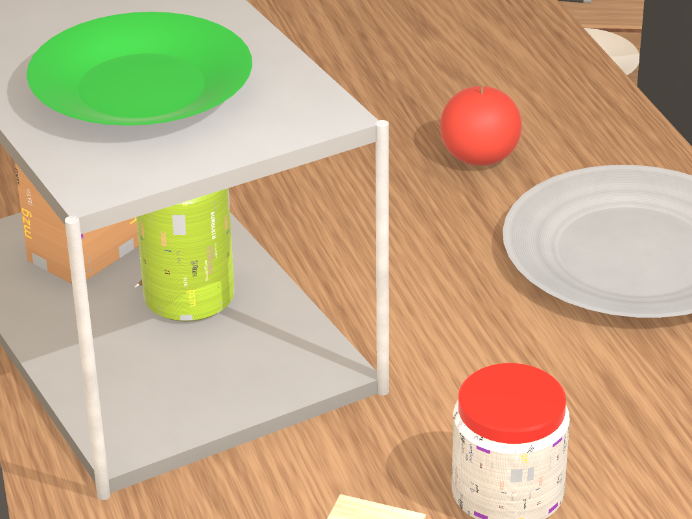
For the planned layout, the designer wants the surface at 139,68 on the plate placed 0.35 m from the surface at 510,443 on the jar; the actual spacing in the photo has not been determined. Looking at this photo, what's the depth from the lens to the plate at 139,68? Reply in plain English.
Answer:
The range from the camera to the plate at 139,68 is 1.56 m.
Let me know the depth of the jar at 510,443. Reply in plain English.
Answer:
The camera sees the jar at 510,443 at a depth of 1.46 m.
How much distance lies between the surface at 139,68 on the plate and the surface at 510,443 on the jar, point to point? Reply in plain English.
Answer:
A string stretched from the surface at 139,68 on the plate to the surface at 510,443 on the jar would measure 0.42 m.
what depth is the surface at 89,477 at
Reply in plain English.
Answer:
Along the camera's viewing axis, the surface at 89,477 is 1.57 m out.
